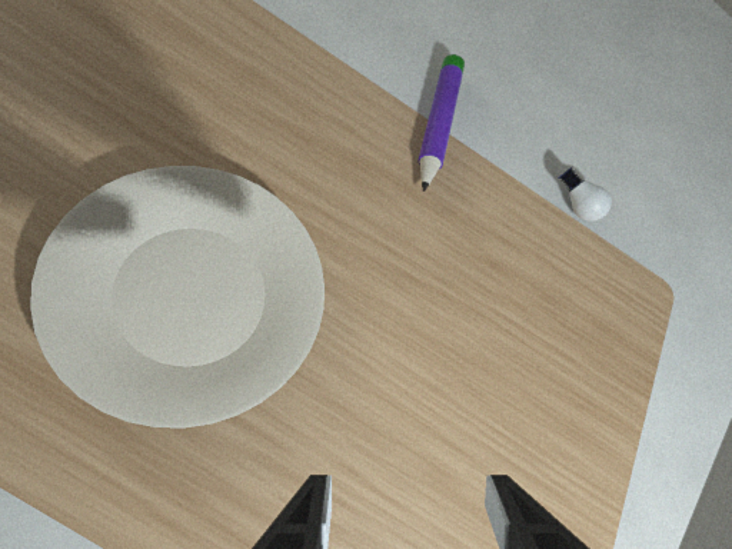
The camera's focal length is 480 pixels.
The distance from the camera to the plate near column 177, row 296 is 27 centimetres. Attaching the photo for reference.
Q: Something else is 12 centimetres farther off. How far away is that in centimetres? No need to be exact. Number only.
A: 39
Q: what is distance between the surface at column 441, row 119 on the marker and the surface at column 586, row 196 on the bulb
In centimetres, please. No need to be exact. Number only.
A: 12
